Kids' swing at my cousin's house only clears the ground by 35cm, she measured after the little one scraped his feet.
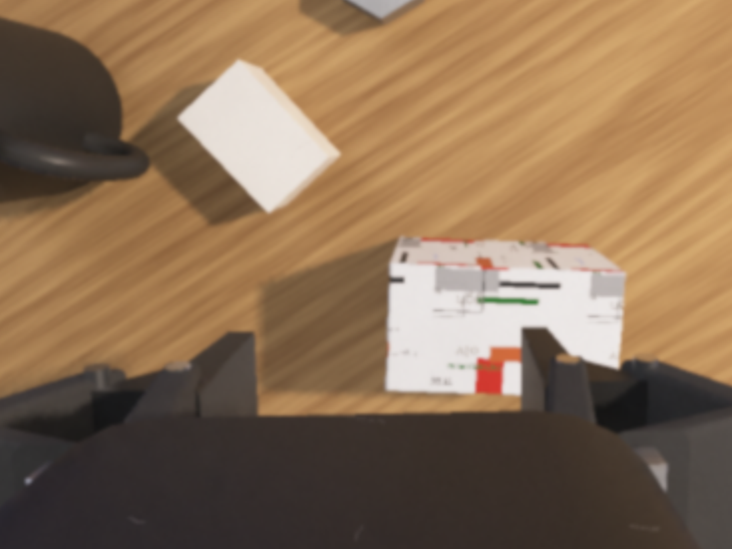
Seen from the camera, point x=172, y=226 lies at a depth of 33cm.
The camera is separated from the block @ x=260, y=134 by 28cm.
